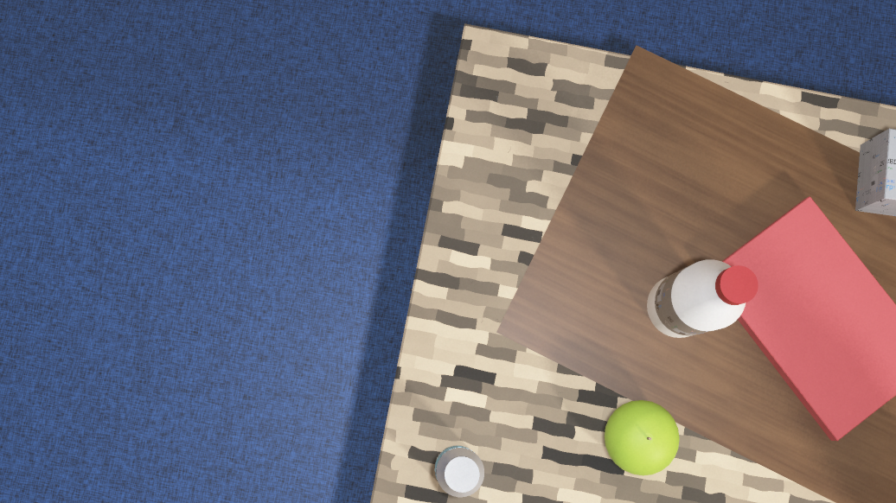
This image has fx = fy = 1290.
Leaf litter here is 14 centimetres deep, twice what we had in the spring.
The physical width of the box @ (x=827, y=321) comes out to 12.9 centimetres.
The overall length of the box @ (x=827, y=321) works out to 19.5 centimetres.
